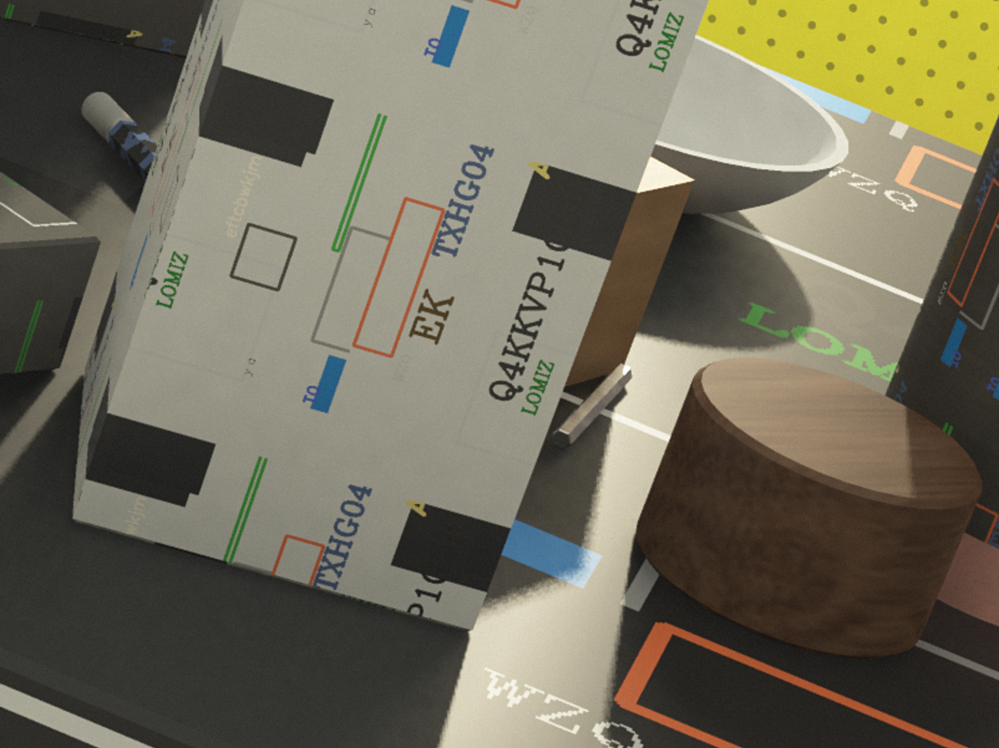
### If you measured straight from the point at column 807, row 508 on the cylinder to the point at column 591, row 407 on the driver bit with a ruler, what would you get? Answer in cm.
9

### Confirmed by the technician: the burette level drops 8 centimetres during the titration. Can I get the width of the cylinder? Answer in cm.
6

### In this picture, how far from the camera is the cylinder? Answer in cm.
74

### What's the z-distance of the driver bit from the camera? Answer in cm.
81

